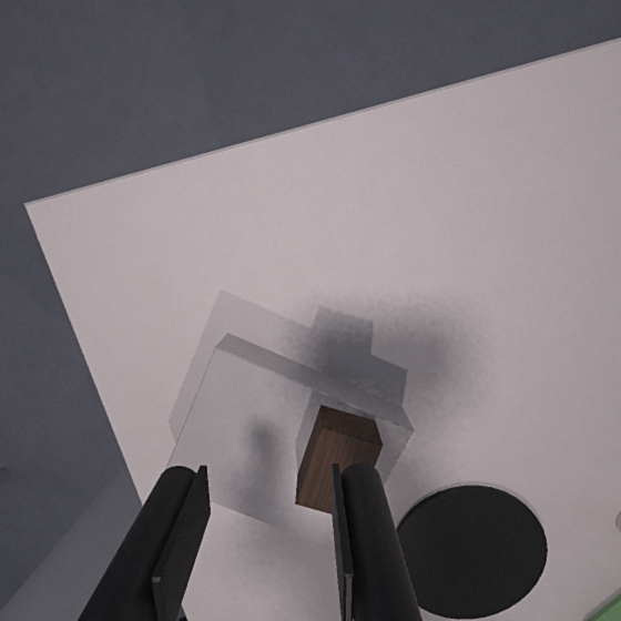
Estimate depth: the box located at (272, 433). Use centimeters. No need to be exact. Roughly 20 cm
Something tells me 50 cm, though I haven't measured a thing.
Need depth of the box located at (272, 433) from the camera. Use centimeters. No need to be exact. Roughly 20 cm
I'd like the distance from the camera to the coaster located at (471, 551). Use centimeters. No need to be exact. Roughly 24 cm
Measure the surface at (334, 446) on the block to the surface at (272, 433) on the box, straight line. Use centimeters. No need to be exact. Roughly 4 cm
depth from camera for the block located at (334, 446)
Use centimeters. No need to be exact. Roughly 17 cm
